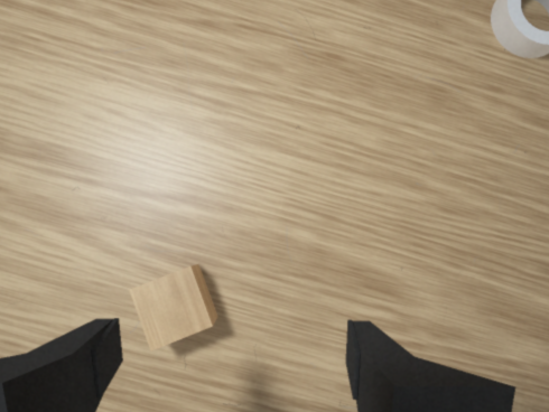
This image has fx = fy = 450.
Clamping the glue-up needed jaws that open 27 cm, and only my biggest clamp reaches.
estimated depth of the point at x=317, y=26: 27.2 cm
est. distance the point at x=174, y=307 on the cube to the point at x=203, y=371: 5.1 cm
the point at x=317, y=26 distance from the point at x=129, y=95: 12 cm
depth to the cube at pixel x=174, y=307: 22.3 cm
